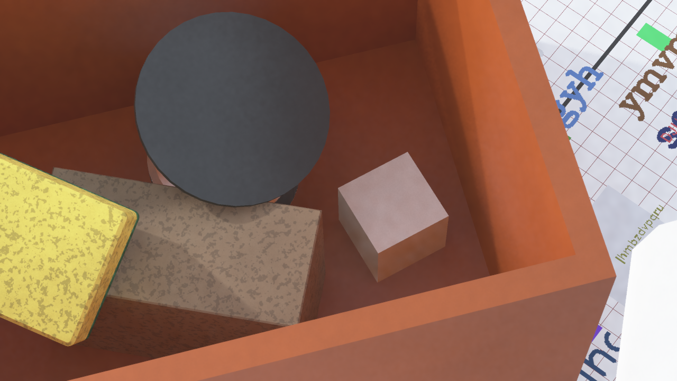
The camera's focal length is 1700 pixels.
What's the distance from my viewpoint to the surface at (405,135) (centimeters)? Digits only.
99
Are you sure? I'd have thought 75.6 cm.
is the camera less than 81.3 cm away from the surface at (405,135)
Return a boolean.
false
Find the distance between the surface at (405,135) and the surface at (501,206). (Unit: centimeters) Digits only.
13.6
